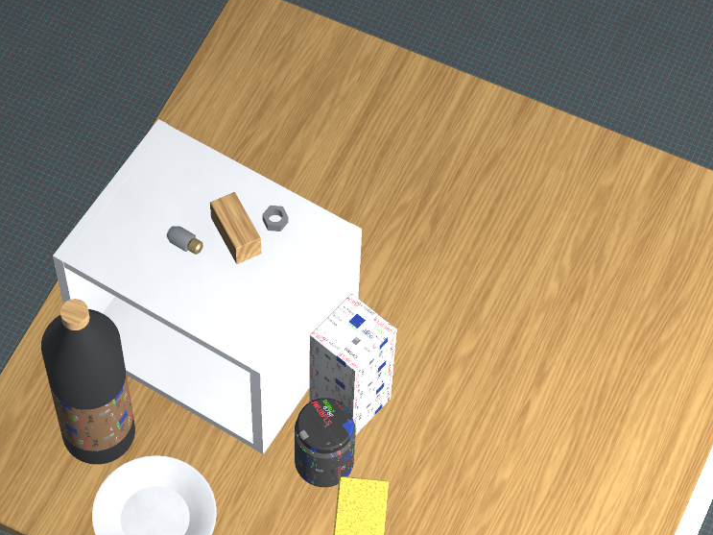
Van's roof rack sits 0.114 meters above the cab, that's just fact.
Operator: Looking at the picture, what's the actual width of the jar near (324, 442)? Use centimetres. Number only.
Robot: 7
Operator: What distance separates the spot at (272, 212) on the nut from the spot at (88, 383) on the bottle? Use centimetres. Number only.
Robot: 29
